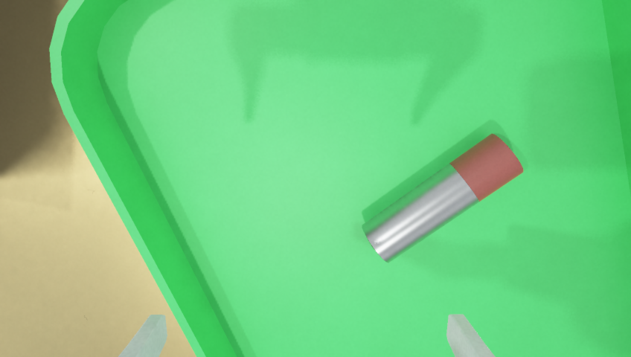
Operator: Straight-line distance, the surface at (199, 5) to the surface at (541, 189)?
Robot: 17.3 centimeters
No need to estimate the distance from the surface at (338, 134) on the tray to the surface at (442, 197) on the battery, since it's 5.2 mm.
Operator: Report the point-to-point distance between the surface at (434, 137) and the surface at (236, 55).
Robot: 9.5 centimeters
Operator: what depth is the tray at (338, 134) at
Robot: 18.7 centimeters
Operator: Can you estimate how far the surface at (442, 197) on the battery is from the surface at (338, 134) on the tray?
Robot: It looks closer to 5.2 centimeters, so I'd double-check that 5.2 mm.
